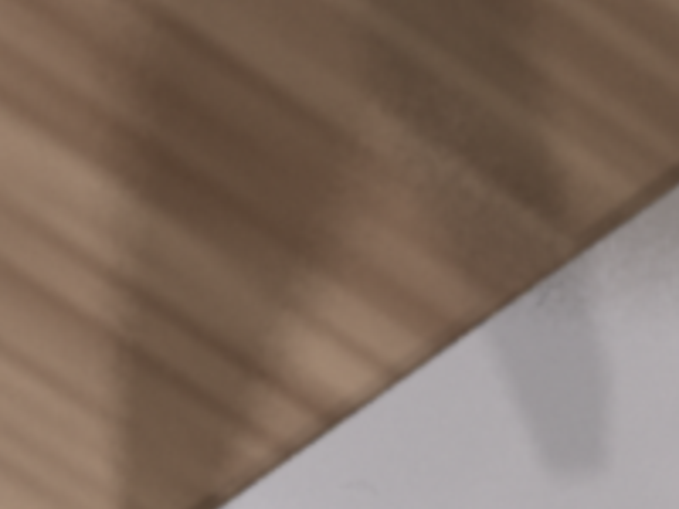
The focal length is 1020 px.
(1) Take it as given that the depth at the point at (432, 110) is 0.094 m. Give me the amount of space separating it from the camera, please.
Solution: 0.094 m
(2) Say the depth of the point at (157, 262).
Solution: 0.096 m
